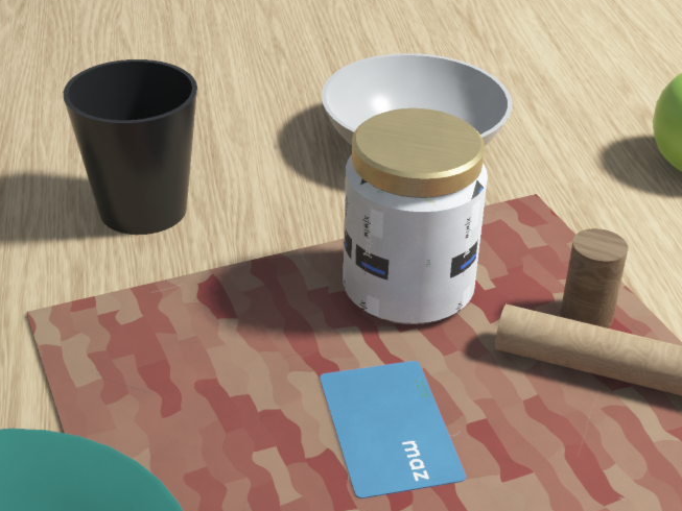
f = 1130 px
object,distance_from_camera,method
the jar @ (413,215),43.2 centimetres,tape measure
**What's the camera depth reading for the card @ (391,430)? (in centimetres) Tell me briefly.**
42.1 centimetres.

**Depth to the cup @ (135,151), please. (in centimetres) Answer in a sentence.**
The depth is 48.7 centimetres.

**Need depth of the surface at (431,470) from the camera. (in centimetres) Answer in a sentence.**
The depth is 40.5 centimetres.

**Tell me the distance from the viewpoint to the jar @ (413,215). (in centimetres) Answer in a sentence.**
That's given as 43.2 centimetres.

